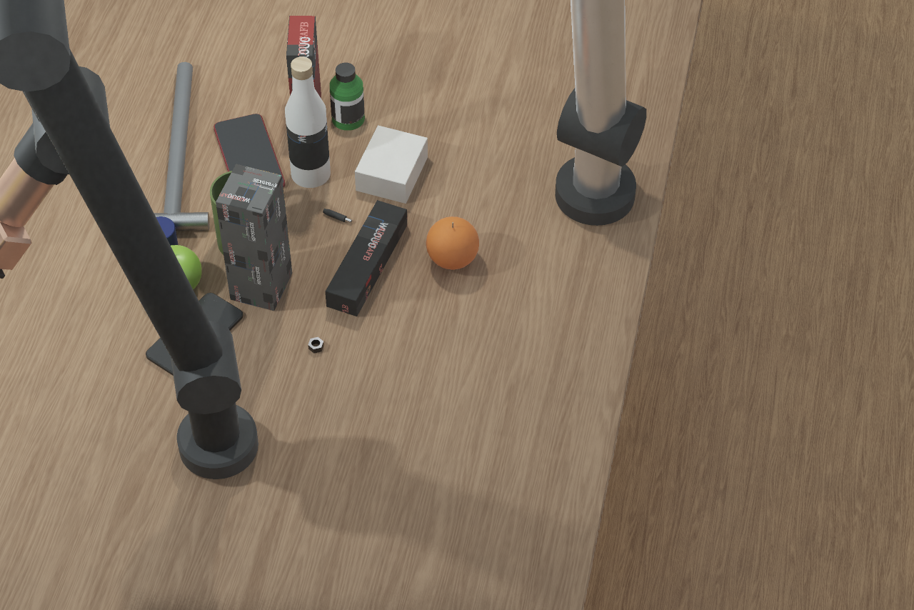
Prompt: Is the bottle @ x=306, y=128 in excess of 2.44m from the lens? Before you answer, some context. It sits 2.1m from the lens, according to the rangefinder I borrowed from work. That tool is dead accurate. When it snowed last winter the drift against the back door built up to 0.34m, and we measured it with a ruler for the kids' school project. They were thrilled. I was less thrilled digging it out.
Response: no

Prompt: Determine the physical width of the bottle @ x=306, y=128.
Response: ~0.05m

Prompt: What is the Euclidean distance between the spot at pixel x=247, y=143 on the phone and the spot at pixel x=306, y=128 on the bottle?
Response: ~0.14m

